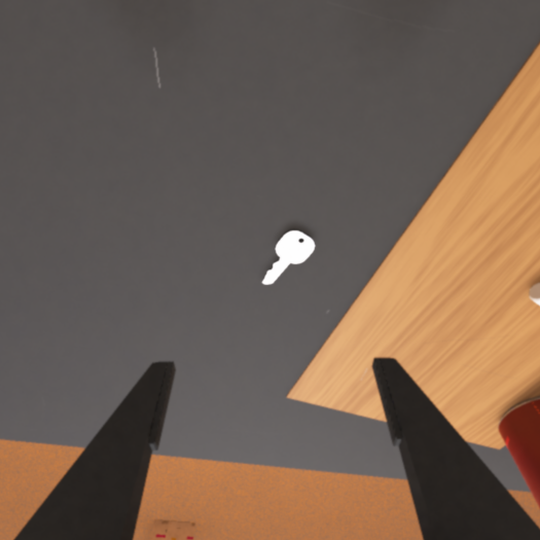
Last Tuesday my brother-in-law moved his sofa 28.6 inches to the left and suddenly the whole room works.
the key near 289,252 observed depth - 8.7 inches.
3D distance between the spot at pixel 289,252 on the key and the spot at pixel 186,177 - 2.8 inches.
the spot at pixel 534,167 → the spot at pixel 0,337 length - 13.4 inches.
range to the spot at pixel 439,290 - 9.5 inches.
